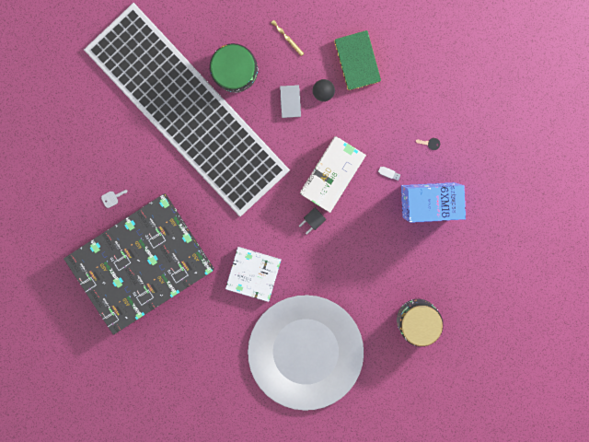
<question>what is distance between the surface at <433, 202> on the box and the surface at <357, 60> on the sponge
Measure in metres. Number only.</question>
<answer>0.33</answer>
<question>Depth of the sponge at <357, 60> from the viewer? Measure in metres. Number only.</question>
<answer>2.91</answer>
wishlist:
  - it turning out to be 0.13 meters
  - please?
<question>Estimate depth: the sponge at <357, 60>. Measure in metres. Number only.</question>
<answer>2.91</answer>
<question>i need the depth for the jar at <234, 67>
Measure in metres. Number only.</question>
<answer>2.8</answer>
